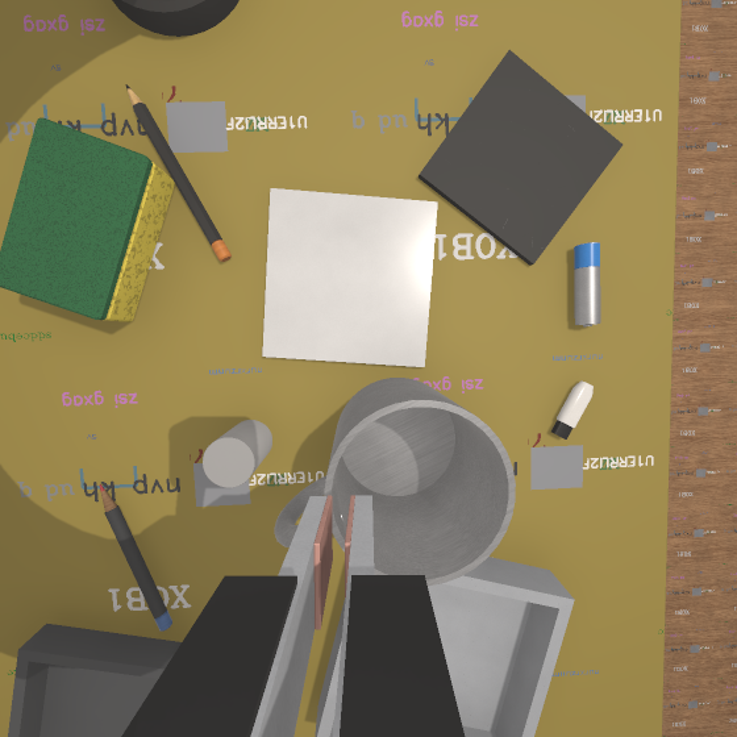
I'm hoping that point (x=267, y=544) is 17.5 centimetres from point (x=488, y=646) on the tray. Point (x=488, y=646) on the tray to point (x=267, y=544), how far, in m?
0.169 m
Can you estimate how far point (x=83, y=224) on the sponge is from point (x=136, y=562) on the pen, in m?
0.207 m
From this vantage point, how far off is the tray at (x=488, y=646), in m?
0.262 m
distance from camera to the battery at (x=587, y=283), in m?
0.234 m
